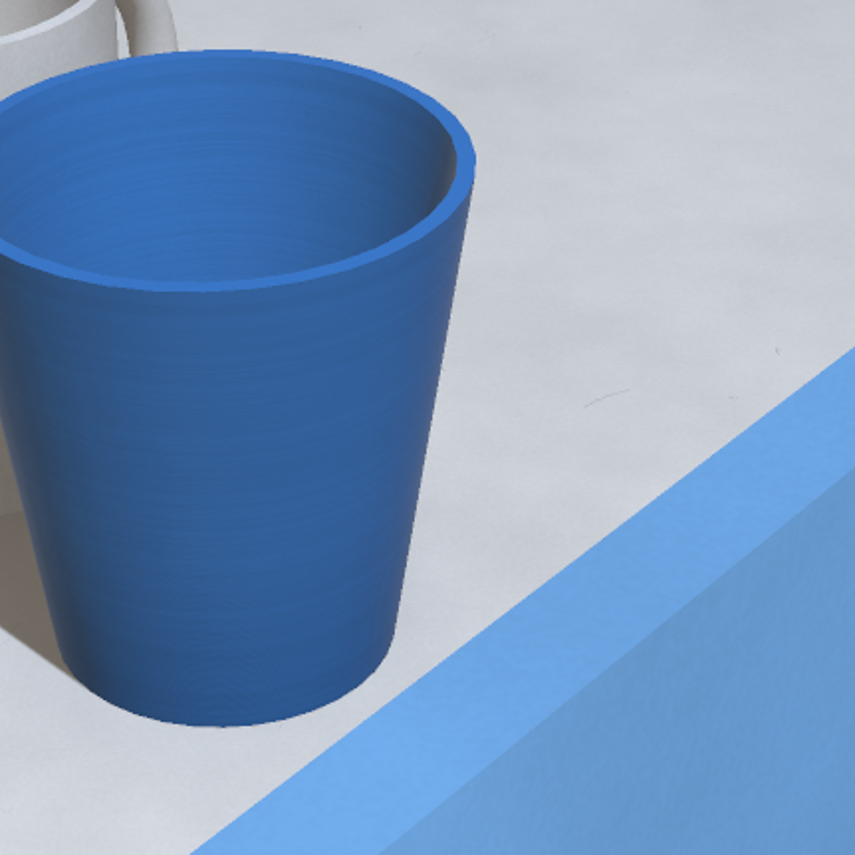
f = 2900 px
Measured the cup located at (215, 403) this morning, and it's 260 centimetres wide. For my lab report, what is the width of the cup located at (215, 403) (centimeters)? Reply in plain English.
I think there's been a mix-up: it looks like 7.5 centimetres, not 260 centimetres.
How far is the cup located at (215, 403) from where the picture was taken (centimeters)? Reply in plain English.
Estimated at 44.4 centimetres.
